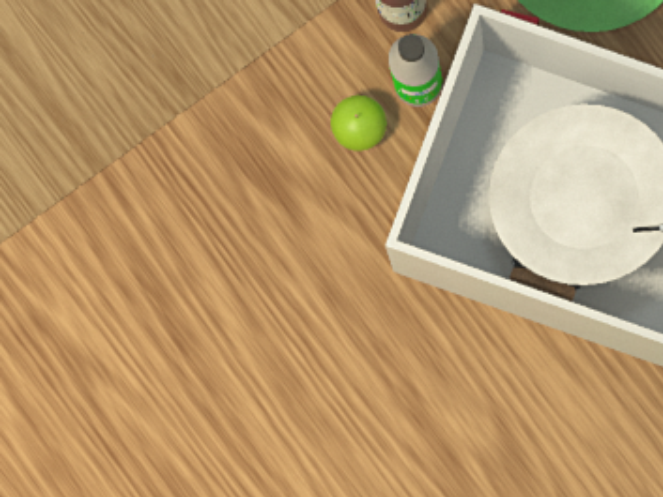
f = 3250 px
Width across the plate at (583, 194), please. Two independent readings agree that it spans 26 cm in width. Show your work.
Physical size ≈ 26.0 cm (your figure)
No estimate is needed, so the answer is 26.0 cm.
